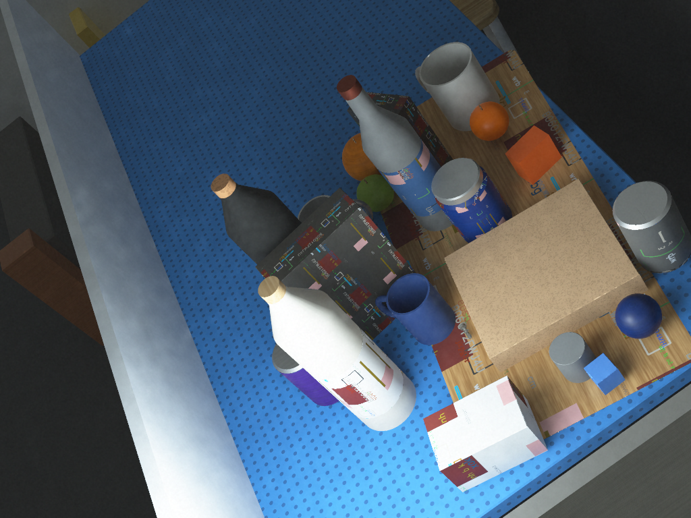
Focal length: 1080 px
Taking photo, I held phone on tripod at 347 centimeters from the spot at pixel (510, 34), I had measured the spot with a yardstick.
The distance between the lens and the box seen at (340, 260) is 158 centimeters.
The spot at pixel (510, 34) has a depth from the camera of 347 centimeters.
